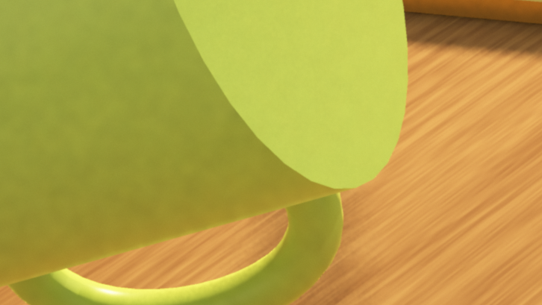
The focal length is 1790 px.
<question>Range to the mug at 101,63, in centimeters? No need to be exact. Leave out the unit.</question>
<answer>25</answer>
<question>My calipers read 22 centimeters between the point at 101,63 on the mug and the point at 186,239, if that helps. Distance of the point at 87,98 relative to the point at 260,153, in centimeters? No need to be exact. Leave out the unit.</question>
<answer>3</answer>
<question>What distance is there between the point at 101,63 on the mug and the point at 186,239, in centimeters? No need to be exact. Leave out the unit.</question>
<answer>22</answer>
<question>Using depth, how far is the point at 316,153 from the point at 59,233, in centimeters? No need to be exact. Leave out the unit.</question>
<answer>4</answer>
